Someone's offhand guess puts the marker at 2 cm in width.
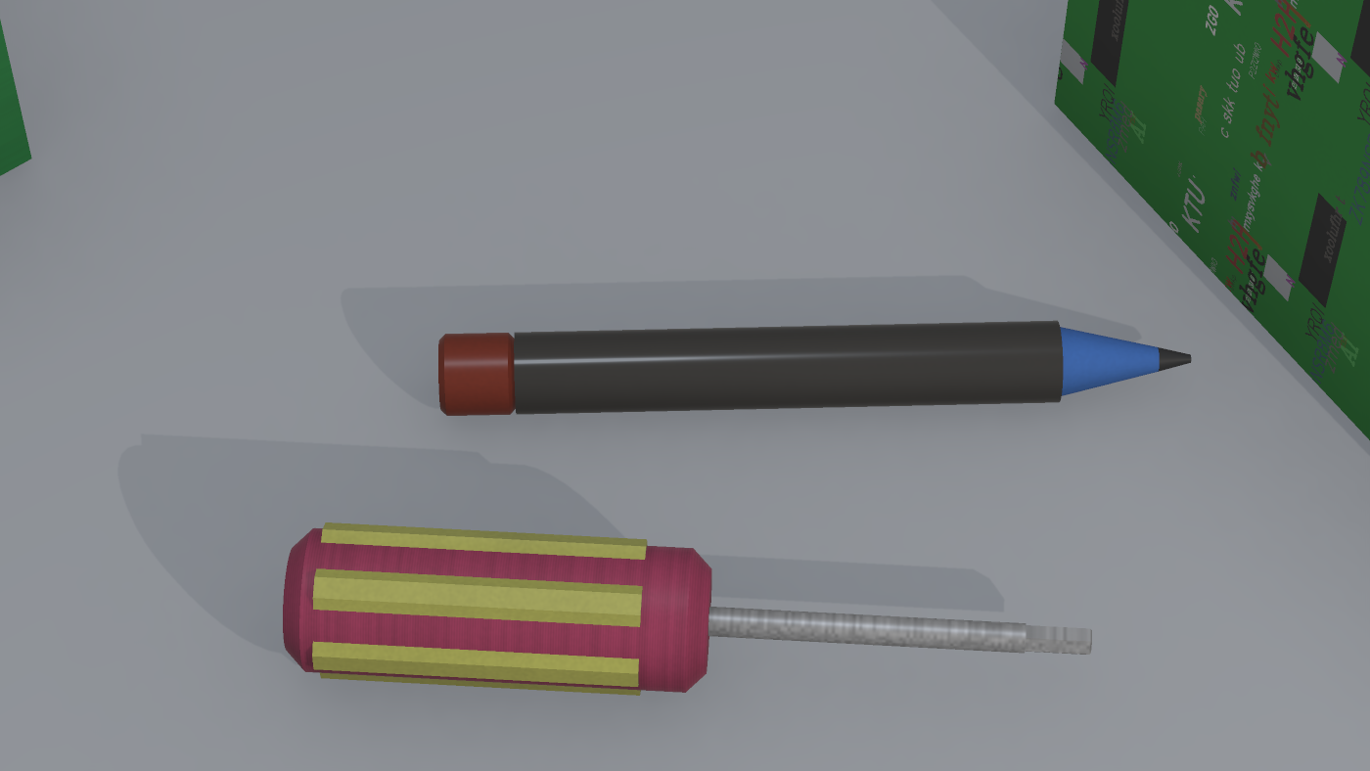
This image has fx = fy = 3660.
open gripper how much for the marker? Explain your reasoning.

Depth ≈ 58.6 cm
Endpoints: (813, 325), (815, 407)
Size in the image = √((815 - 813)² + (407 - 325)²) = 82 px
Physical size = depth × size in the image / focal length = 58.6 × 82 / 3660 = 1.3 cm
